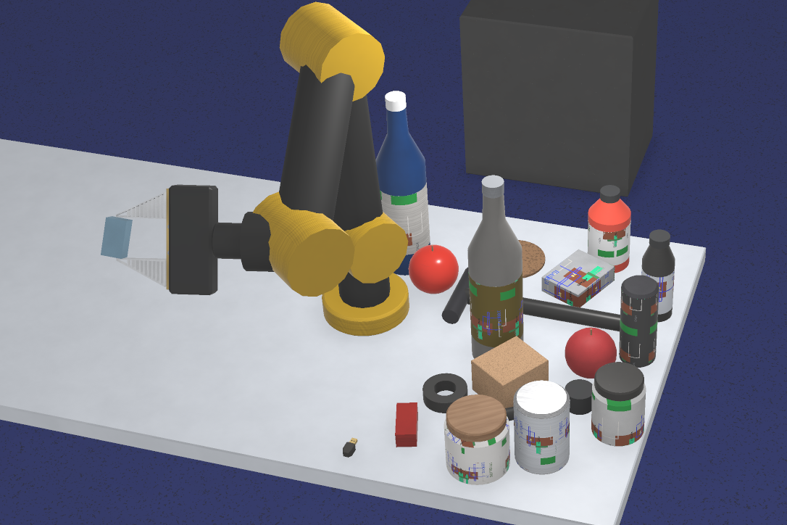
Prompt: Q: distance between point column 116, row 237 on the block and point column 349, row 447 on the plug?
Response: 0.42 metres

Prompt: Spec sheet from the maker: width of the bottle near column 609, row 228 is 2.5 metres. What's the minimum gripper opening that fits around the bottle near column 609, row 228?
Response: Roughly 0.06 metres. The 2.5 metres figure must have the wrong number or unit.

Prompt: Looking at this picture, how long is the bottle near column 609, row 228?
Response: 0.12 metres

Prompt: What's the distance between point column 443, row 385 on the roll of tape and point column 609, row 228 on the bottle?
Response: 0.37 metres

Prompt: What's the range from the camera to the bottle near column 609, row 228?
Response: 2.45 metres

